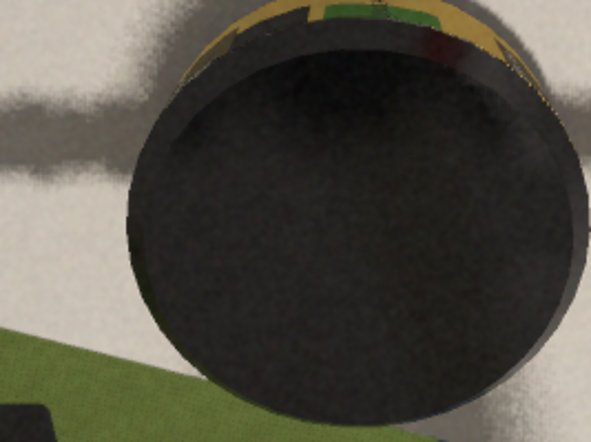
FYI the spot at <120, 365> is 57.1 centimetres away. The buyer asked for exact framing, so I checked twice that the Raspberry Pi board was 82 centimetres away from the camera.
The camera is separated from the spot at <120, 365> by 57.1 centimetres.
